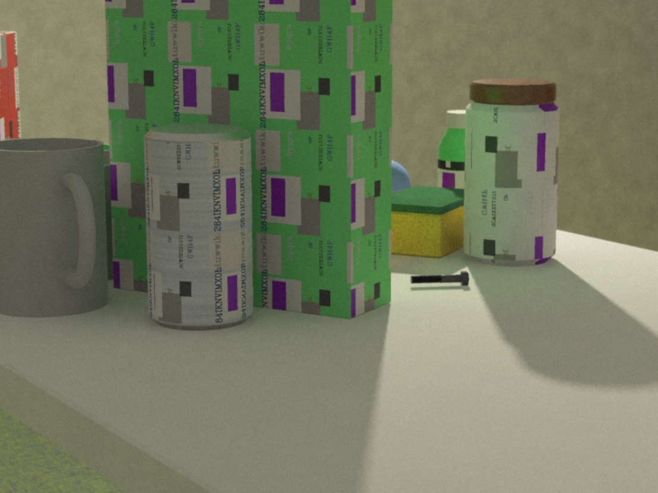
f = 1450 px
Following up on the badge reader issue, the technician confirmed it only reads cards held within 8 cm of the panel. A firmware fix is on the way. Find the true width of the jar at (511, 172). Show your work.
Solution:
Depth ≈ 109.4 cm
Opposite edges: (465, 171), (557, 173)
Span in the image = √((557 − 465)² + (173 − 171)²) = 92 px
Real span = depth × span in the image ÷ focal length = 109.4 × 92 ÷ 1450 = 6.9 cm
